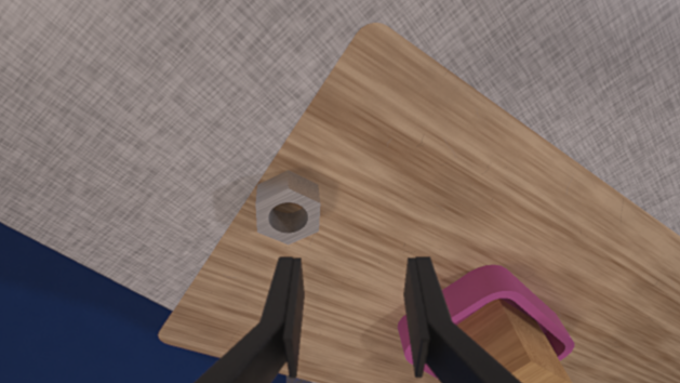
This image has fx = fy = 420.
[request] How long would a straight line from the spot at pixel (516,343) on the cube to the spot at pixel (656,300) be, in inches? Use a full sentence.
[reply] Measured point to point, the spot at pixel (516,343) on the cube and the spot at pixel (656,300) are 6.8 in apart.
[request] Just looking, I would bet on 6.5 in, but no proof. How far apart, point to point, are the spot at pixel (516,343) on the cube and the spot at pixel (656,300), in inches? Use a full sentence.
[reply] The segment joining the spot at pixel (516,343) on the cube and the spot at pixel (656,300) has a length of 6.8 in.
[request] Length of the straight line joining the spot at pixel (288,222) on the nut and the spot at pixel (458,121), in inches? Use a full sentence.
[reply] The Euclidean distance from the spot at pixel (288,222) on the nut to the spot at pixel (458,121) measures 4.9 in.
